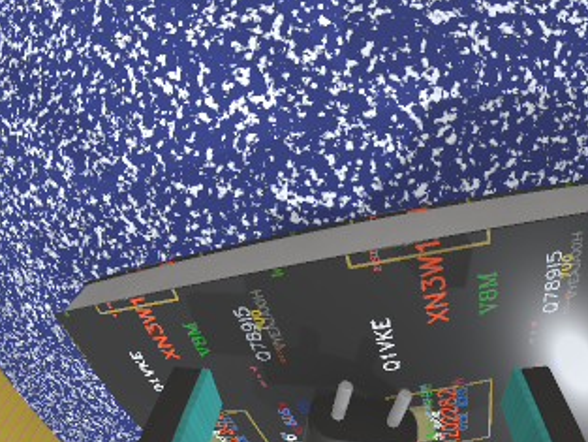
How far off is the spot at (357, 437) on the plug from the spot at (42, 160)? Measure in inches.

6.4 in

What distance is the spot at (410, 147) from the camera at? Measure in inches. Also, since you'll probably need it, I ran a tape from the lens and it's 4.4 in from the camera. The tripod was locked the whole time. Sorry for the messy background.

4.4 in

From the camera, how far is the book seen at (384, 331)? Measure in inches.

4.3 in

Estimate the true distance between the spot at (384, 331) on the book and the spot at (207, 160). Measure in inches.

3.2 in

